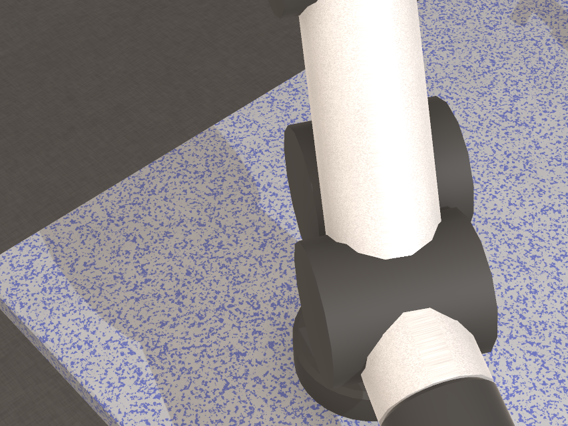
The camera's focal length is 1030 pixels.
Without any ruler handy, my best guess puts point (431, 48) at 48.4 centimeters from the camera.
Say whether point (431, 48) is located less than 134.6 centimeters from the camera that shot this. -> yep
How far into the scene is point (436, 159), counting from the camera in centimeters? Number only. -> 59.7
